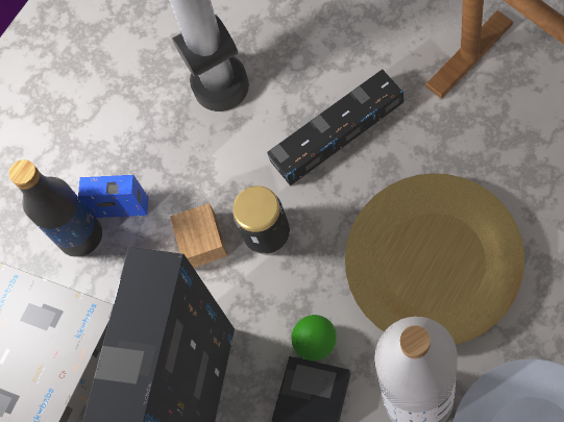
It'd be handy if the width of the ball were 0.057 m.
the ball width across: 0.055 m
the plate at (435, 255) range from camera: 1.461 m
